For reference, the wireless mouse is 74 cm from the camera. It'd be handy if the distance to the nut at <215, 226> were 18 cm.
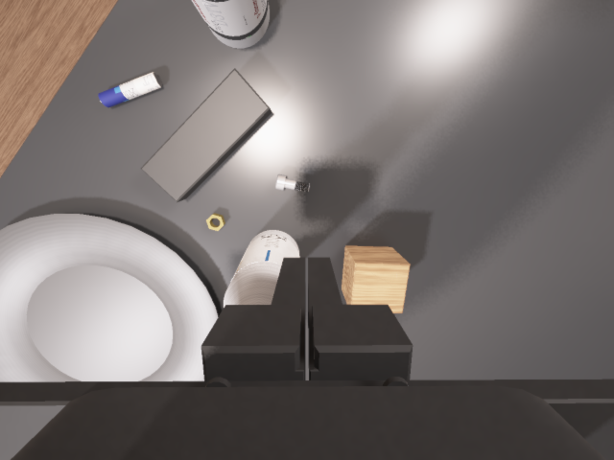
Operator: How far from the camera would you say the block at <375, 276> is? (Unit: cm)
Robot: The camera is 21.1 cm from the block at <375, 276>.
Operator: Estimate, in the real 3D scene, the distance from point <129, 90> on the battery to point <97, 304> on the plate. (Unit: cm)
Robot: 18.6 cm
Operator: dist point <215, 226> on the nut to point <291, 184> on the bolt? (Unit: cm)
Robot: Close to 7.5 cm.
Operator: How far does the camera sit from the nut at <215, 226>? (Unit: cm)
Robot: I'd say 23.4 cm.
